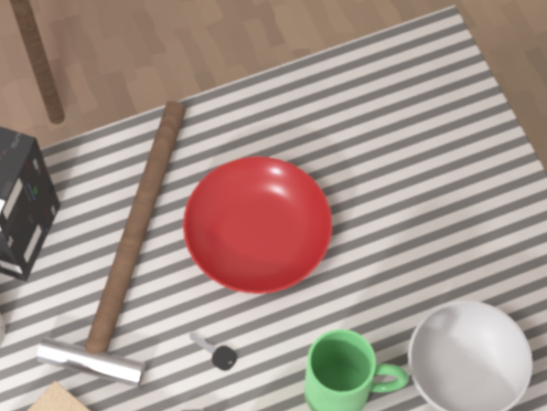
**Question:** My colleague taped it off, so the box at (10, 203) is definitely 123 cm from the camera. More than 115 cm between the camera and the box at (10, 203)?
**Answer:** Yes.

